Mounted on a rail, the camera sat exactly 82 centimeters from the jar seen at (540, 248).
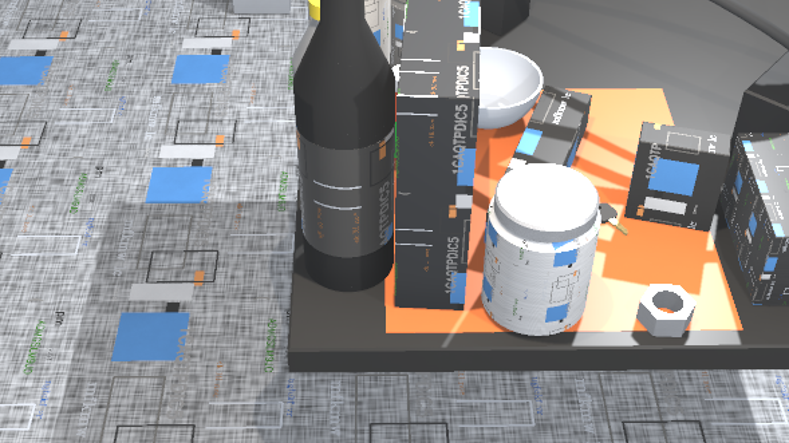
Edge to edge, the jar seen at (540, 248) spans 8.1 centimeters.
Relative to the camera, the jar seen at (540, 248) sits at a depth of 82 centimeters.
